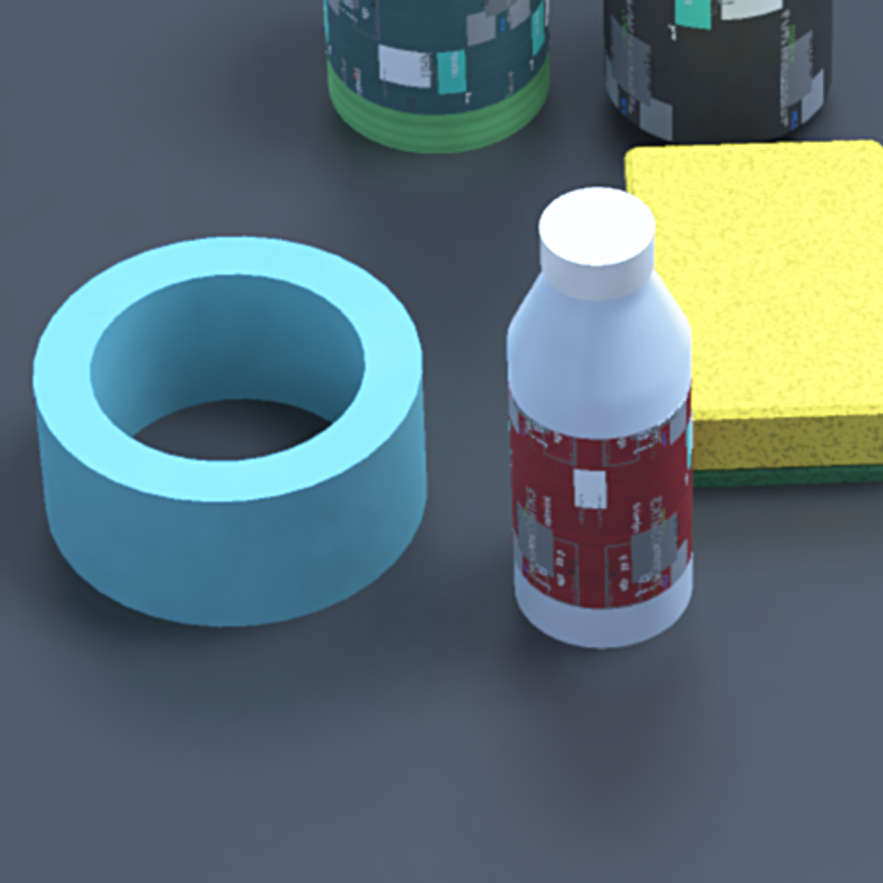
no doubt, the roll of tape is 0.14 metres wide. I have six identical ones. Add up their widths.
It works out to 0.84 metres.
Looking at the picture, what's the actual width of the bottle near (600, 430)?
In reality, the bottle near (600, 430) is 0.06 metres wide.
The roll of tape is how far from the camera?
The depth of the roll of tape is 2.4 metres.
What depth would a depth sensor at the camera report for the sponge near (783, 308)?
Along the camera's viewing axis, the sponge near (783, 308) is 2.51 metres out.
